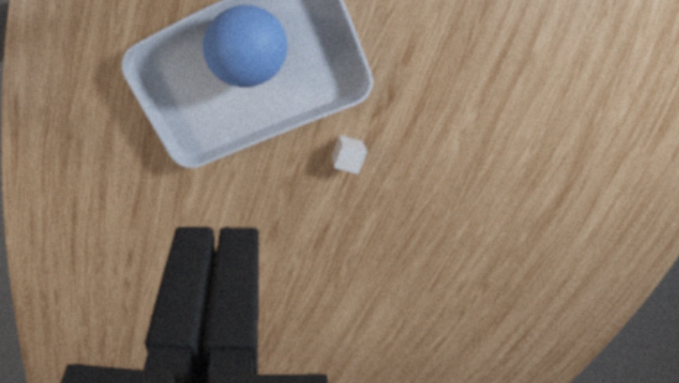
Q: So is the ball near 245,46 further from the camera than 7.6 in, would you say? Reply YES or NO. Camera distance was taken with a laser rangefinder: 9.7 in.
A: YES
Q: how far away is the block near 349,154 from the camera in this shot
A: 13.1 in
